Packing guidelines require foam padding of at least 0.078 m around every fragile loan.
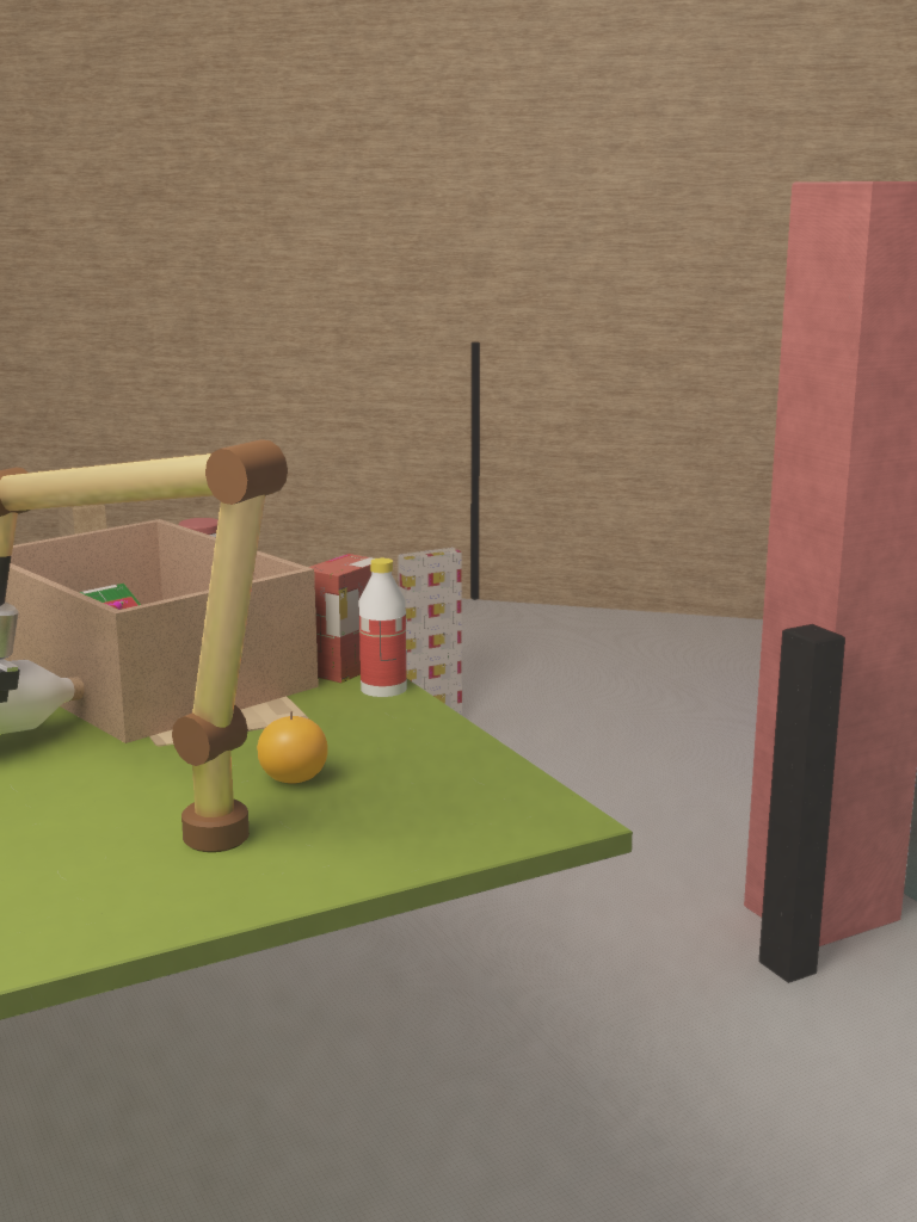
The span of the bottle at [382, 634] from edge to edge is 0.06 m.
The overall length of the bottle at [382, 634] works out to 0.19 m.
